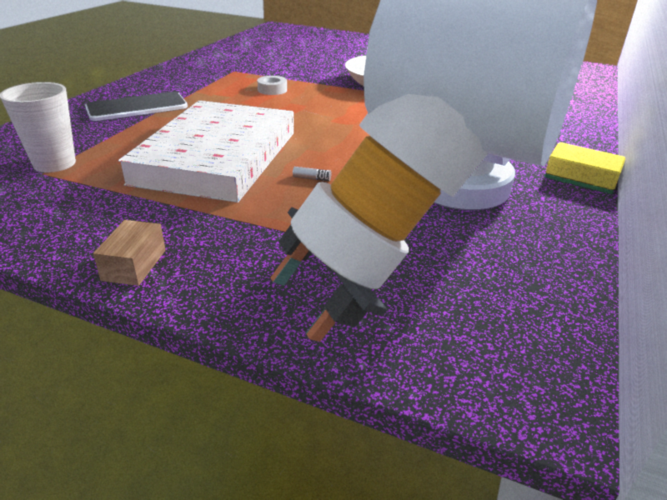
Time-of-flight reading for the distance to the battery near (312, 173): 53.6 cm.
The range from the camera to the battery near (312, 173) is 53.6 cm.
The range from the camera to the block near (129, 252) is 38.9 cm.
